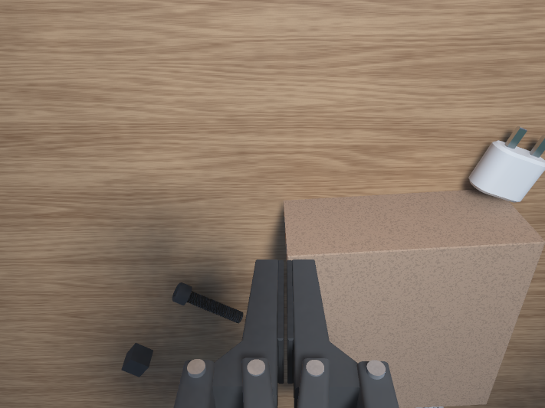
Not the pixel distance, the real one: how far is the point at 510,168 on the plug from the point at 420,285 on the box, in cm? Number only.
10.7
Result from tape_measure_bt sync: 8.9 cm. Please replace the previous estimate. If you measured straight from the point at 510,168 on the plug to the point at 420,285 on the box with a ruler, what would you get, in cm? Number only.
8.9
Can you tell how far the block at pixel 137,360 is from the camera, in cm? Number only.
35.3
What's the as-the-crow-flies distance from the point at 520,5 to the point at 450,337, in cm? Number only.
20.1
